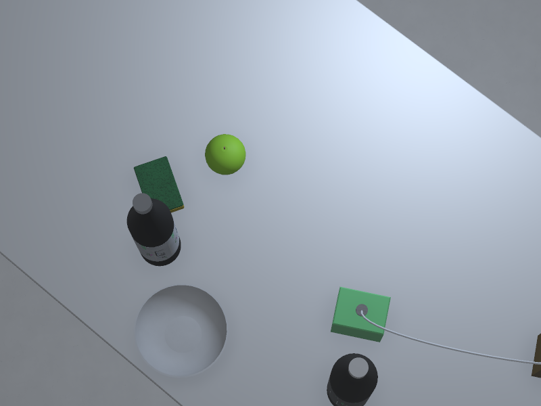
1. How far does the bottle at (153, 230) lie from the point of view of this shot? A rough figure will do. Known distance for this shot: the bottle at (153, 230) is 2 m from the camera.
2 m
